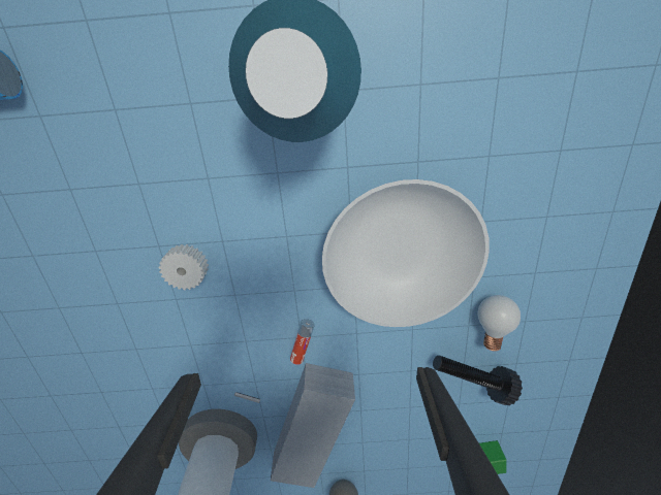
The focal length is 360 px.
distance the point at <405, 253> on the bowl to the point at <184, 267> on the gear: 20 cm
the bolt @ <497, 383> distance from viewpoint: 37.5 cm
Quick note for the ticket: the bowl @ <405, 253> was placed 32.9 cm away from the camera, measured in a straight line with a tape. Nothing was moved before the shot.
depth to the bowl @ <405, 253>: 32.9 cm
